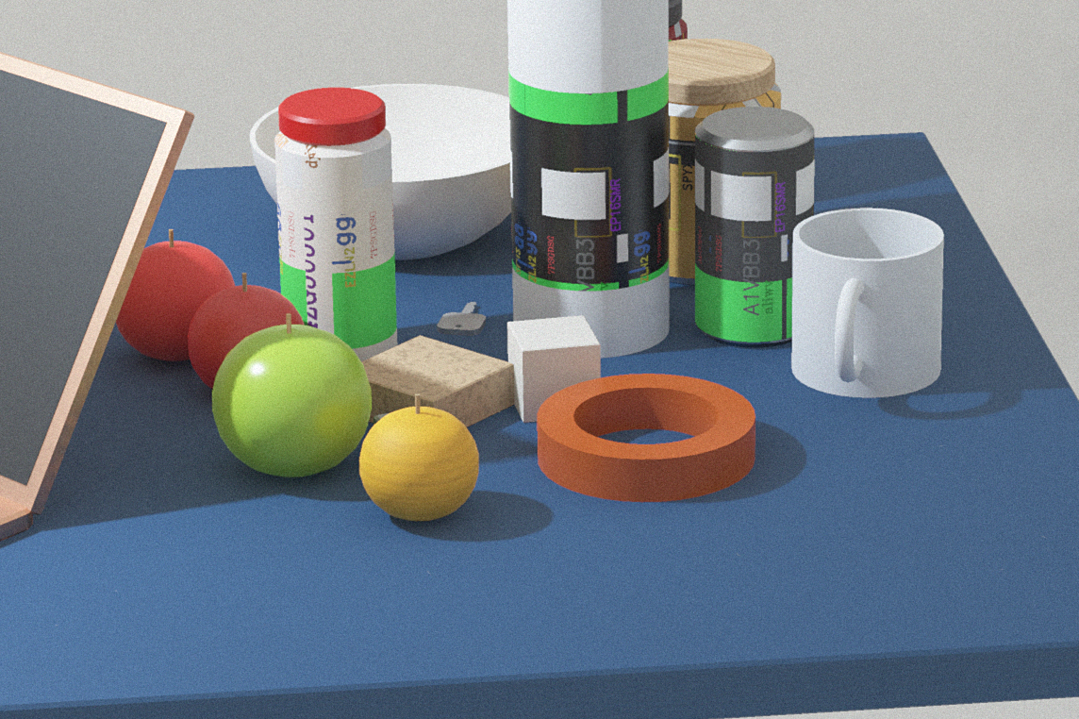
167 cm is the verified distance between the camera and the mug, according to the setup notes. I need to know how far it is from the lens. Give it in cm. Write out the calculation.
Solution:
Depth: about 167.0 cm (given)
No estimate is needed, so the answer is 167.0 cm.
